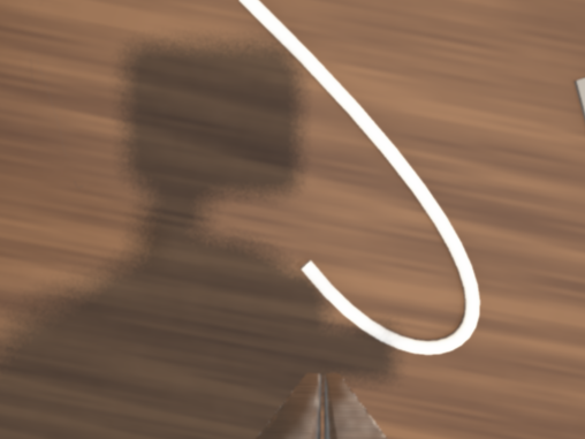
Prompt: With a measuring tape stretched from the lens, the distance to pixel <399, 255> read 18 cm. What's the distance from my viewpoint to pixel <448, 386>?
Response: Pixel <448, 386> is at a depth of 18 cm.

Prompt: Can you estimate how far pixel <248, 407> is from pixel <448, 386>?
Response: The distance from pixel <448, 386> to pixel <248, 407> is 7 cm.

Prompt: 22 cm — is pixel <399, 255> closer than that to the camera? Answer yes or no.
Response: yes

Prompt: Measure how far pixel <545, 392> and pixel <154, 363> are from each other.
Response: From pixel <545, 392> to pixel <154, 363> it is 13 cm.

